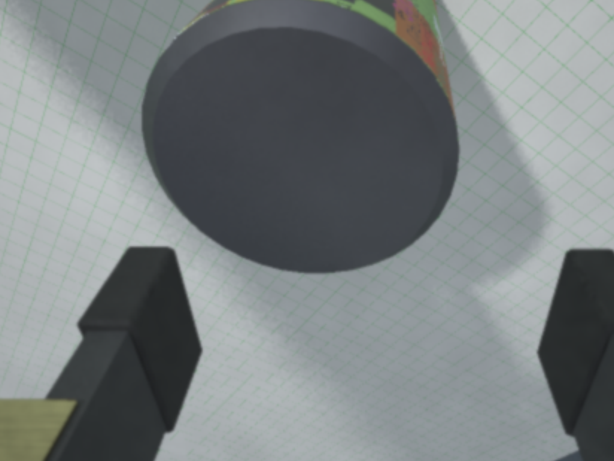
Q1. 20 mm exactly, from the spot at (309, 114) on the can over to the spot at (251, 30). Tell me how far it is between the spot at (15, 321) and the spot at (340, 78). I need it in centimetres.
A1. 35.8

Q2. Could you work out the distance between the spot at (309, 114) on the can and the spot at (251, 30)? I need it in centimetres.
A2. 2

